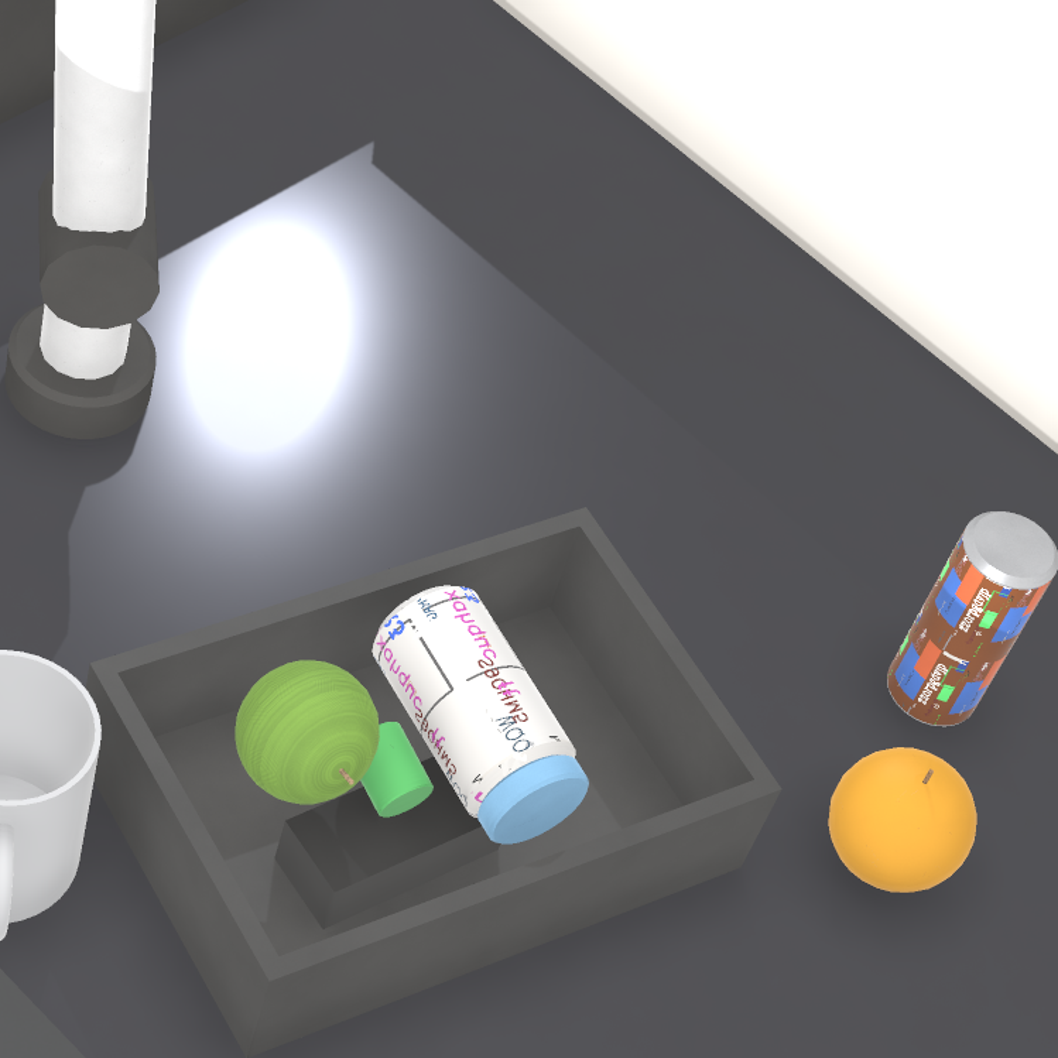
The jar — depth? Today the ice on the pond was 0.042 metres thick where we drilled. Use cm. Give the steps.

Actual size ≈ 13.8 cm
Endpoints: (410, 598), (550, 828)
Apparent size = √((550 − 410)² + (828 − 598)²) = 269 px
Focal length ≈ 2820 px
Depth = focal length × actual size / apparent size = 2820 × 13.8 / 269 = 144.7 cm
